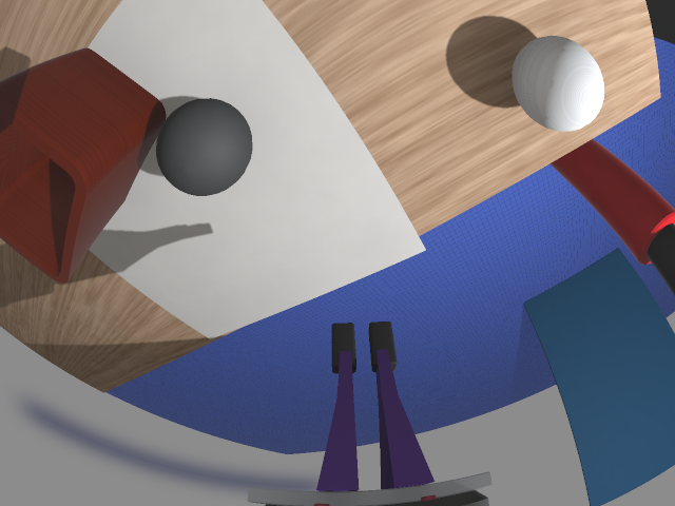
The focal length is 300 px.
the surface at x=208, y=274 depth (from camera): 26.6 centimetres
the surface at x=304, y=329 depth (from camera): 168.2 centimetres
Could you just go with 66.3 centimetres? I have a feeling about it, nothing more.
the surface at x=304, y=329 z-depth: 168.2 centimetres
